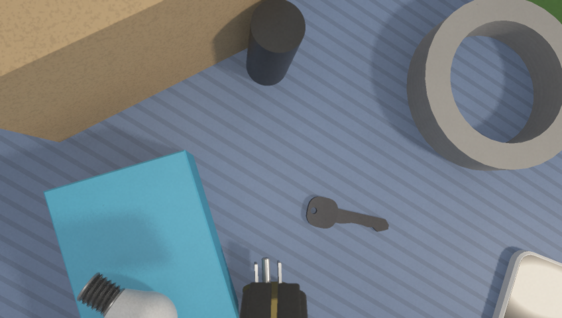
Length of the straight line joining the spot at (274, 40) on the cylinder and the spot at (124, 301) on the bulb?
132 mm
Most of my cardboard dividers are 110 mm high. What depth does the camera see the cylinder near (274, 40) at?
173 mm
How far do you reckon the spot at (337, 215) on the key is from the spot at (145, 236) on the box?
112 mm
